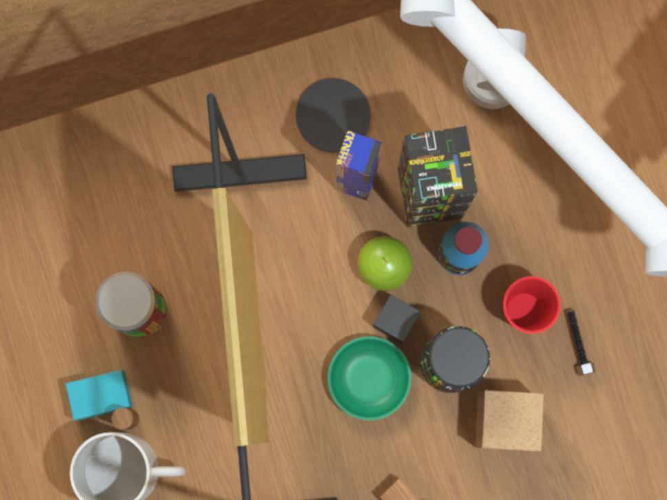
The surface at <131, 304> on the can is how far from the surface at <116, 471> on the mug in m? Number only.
0.2

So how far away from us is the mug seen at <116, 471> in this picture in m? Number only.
1.7

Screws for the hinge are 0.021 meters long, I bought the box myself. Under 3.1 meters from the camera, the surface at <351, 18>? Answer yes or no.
yes

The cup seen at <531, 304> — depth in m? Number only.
1.7

